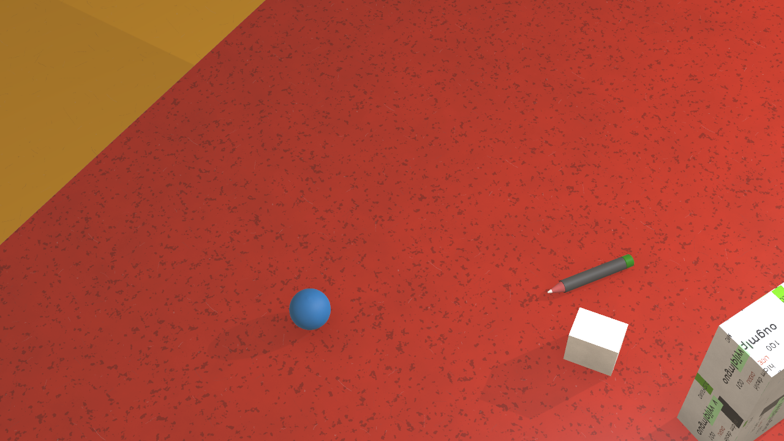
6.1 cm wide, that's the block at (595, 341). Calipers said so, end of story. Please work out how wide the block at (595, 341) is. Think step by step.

Physical size = 6.1 cm (your figure)
No estimate is needed, so the answer is 6.1 cm.
